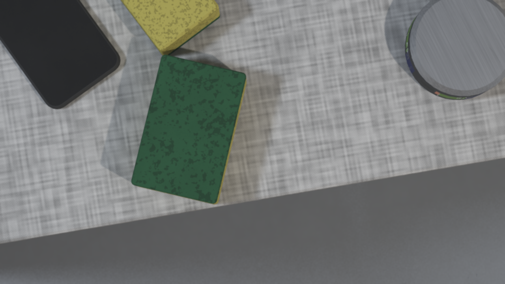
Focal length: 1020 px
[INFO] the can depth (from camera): 808 mm
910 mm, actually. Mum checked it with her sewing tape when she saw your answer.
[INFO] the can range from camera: 910 mm
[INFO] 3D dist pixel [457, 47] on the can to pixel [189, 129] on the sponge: 250 mm
